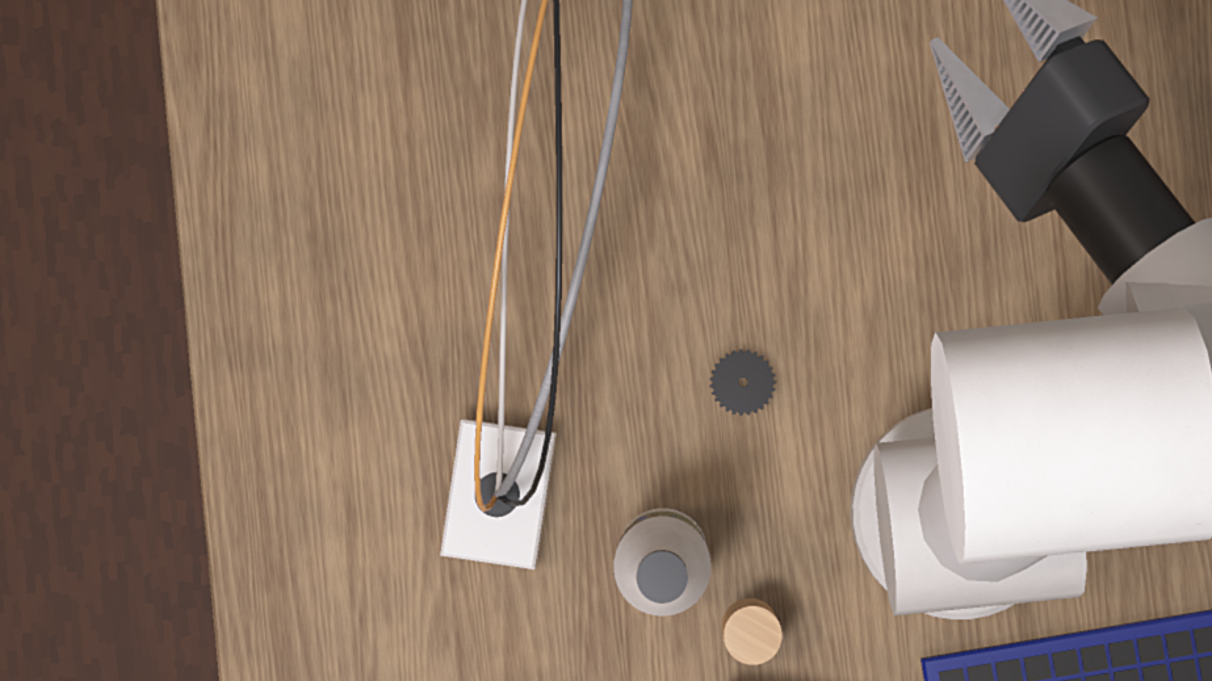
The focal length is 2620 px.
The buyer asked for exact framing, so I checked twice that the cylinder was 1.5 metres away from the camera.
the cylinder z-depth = 1.5 metres
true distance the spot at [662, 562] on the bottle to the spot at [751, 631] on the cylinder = 0.16 metres
